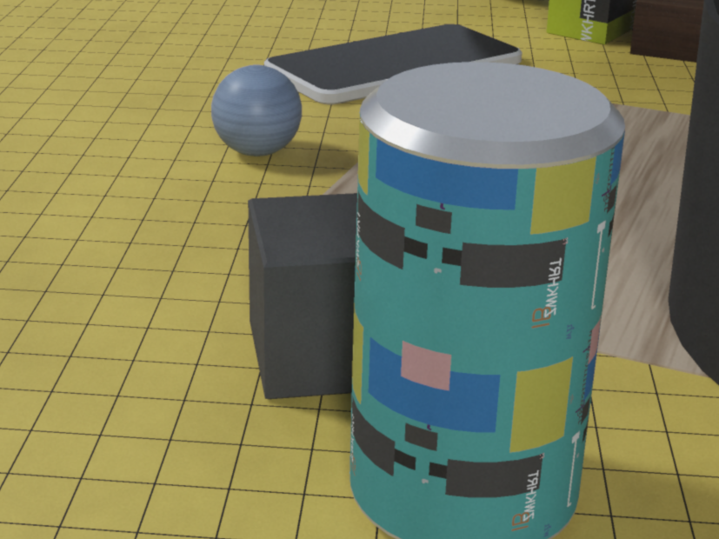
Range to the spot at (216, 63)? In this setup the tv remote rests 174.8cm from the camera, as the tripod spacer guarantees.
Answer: I'd say 71.4cm.
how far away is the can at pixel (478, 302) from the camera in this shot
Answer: I'd say 30.2cm.
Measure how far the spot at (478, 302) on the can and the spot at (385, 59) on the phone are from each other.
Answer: 41.8cm or so.
